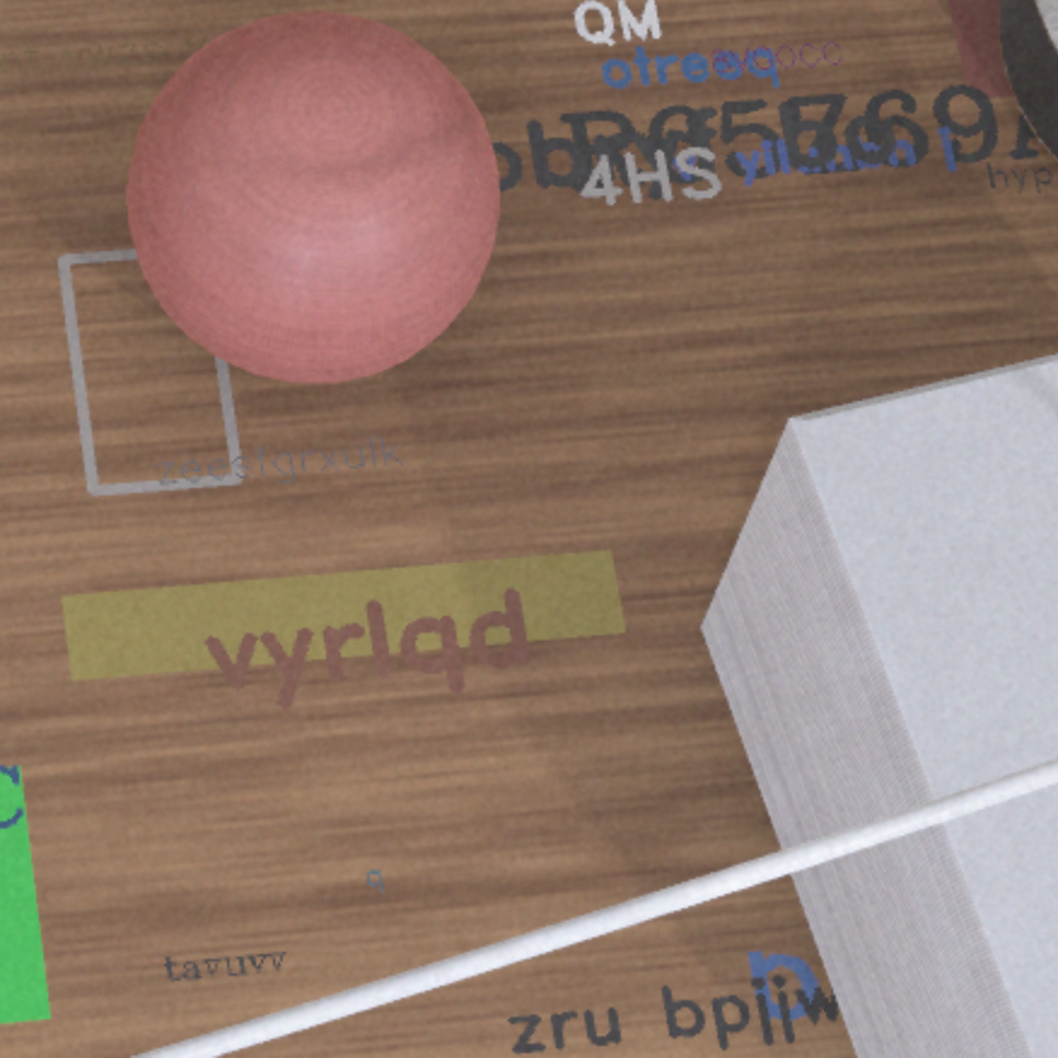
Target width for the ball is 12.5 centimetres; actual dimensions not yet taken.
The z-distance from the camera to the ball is 93.4 centimetres.
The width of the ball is 6.5 centimetres.
